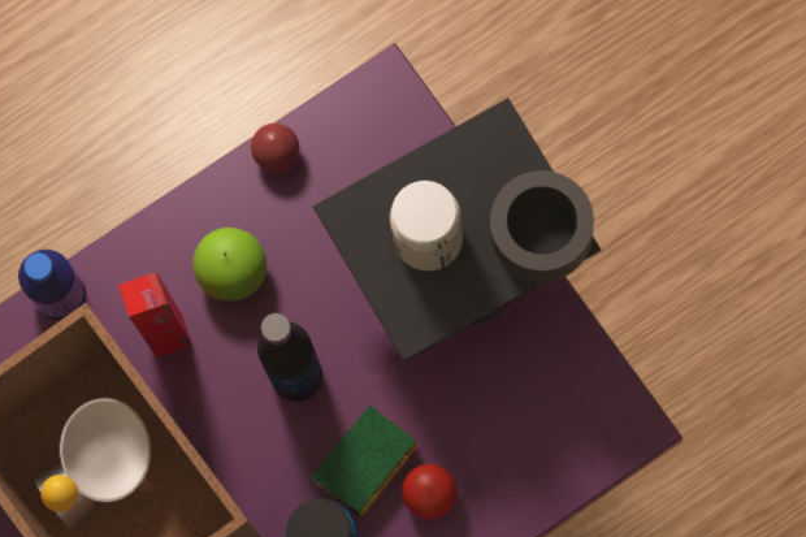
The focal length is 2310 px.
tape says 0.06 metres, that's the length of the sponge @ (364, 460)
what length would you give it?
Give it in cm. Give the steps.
Physical size = 6.0 cm (as stated)
Answer: 6.0 cm
